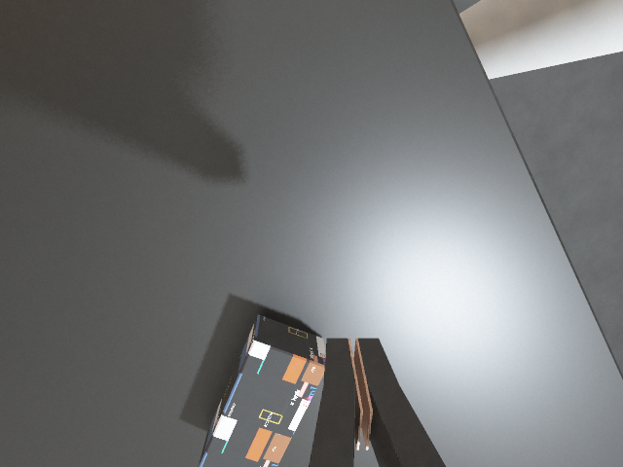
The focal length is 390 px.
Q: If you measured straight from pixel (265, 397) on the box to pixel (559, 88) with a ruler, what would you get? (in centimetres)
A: 85.6 centimeters.
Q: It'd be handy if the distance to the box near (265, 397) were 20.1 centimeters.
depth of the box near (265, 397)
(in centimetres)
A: 19 centimeters.
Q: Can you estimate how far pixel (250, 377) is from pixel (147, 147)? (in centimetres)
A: 12 centimeters.
